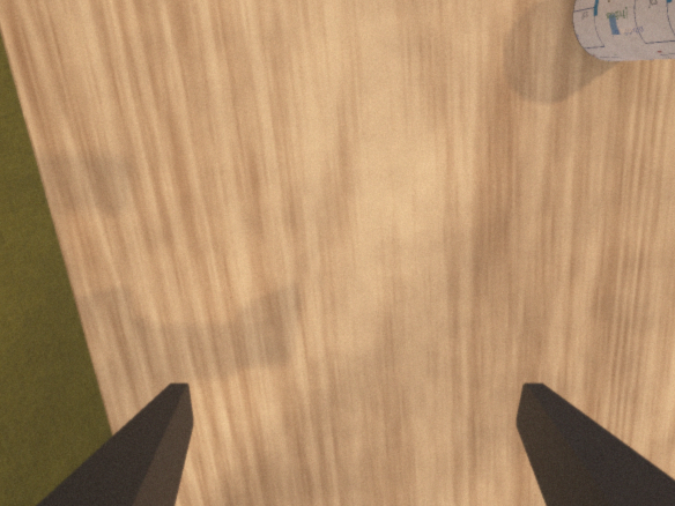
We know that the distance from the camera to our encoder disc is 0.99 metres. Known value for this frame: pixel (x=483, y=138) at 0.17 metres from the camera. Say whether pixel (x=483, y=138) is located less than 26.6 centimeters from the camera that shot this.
Yes
